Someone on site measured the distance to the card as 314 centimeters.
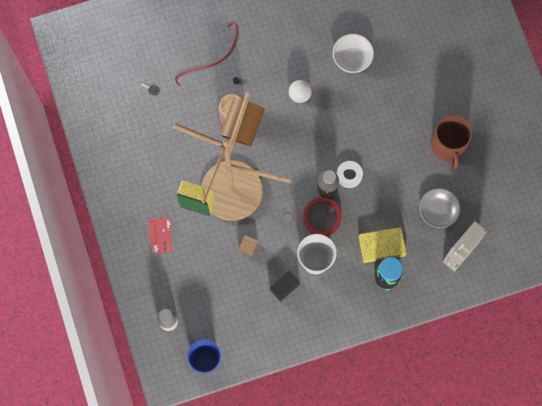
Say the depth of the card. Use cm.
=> The card sits 314 centimeters from the camera.
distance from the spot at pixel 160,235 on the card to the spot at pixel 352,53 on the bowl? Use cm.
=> In the real scene, the spot at pixel 160,235 on the card and the spot at pixel 352,53 on the bowl are separated by 67 centimeters, point to point.
